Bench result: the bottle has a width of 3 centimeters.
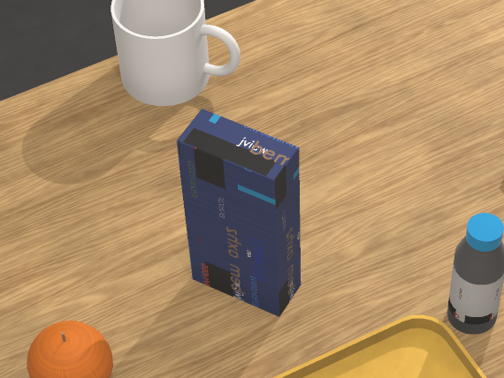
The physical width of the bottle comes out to 3 centimeters.
